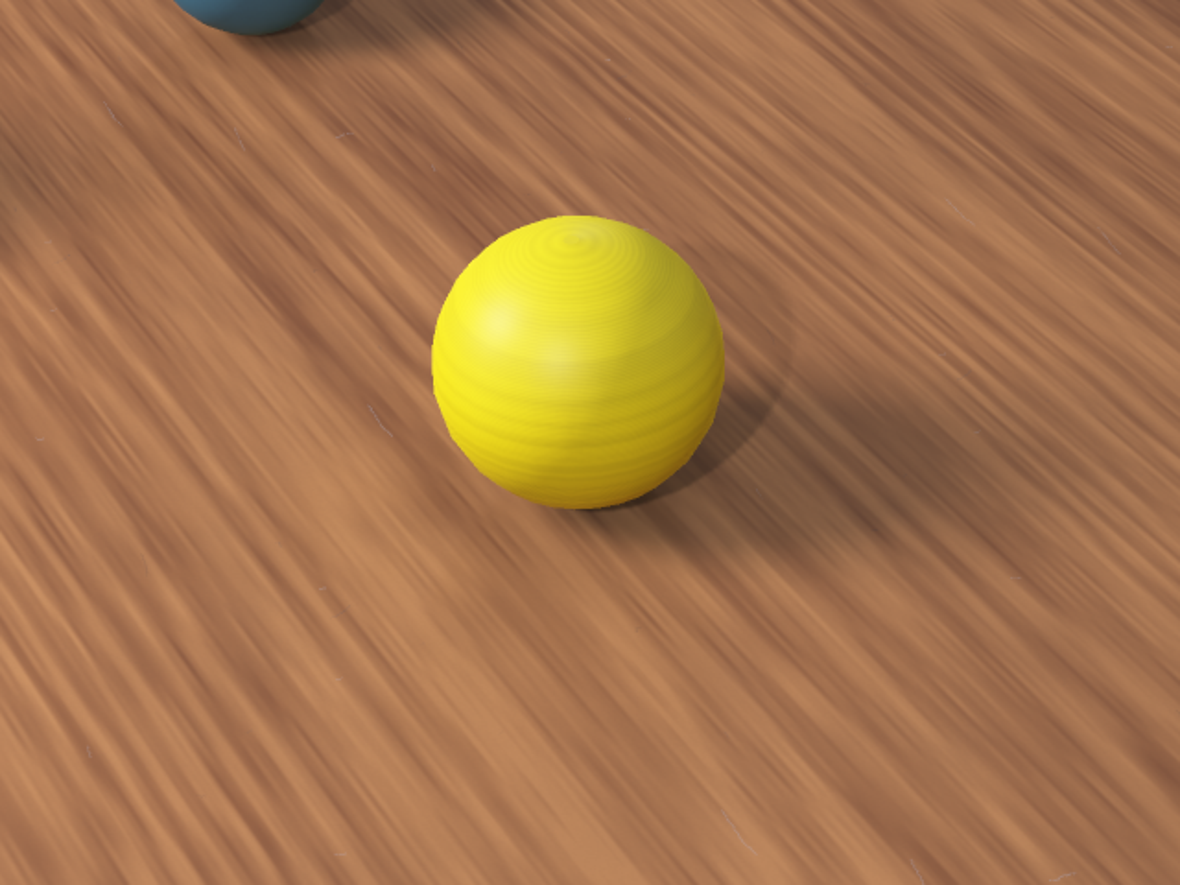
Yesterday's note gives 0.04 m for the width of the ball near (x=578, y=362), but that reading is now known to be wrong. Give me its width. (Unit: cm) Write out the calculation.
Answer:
Distance ≈ 75.3 cm
Opposite edges: (432, 362), (723, 362)
Size in pixels = 723 - 432 = 291 px
Focal length ≈ 3360 px
Actual size = distance × size in pixels / focal length = 75.3 × 291 / 3360 = 6.5 cm
